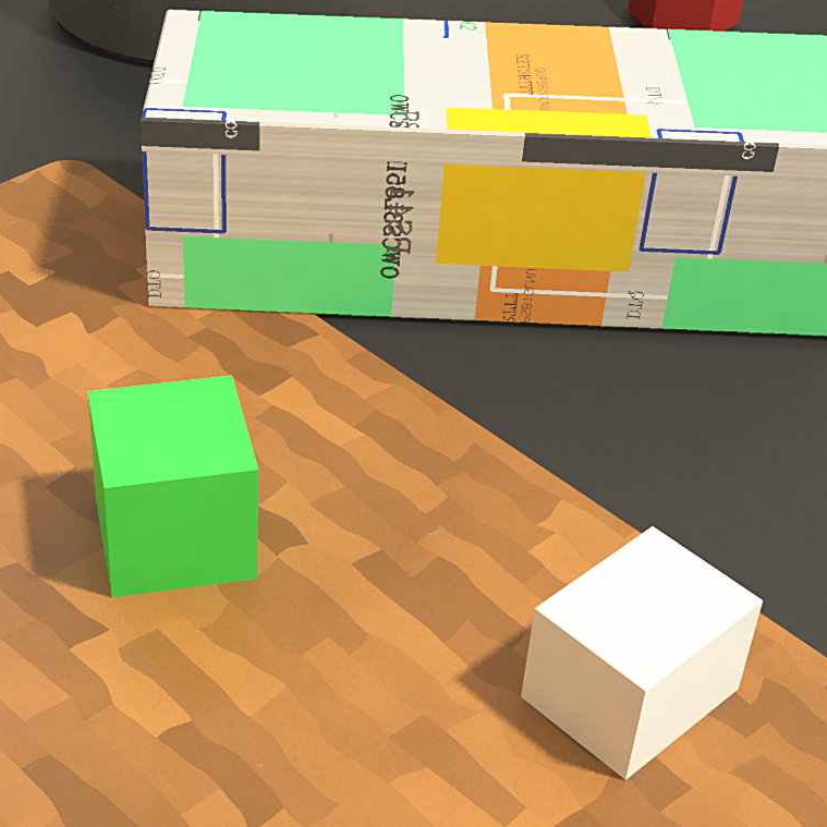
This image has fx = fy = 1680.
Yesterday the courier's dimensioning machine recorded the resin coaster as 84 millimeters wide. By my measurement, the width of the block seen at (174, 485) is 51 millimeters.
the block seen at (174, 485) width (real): 51 millimeters
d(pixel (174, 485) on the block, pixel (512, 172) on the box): 194 millimeters
